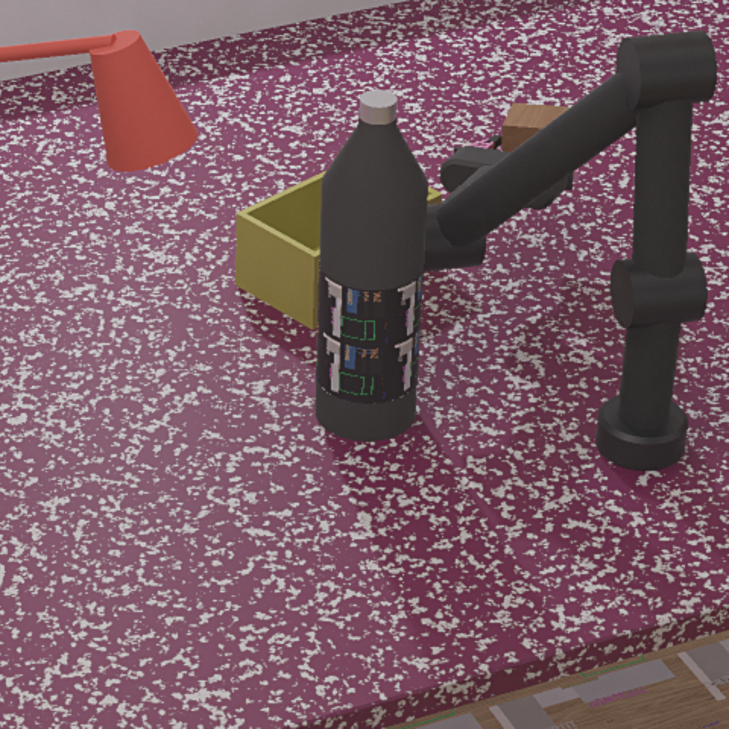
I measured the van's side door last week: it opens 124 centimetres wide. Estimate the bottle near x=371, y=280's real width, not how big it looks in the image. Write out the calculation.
Depth: about 212.6 cm
Edges: (319, 264), (422, 267)
Span in pixels = sqrt((422 - 319)^2 + (267 - 264)^2) = 103 px
Focal length: about 2550 px
Physical span = depth * span in pixels / focal length = 212.6 * 103 / 2550 = 8.6 cm
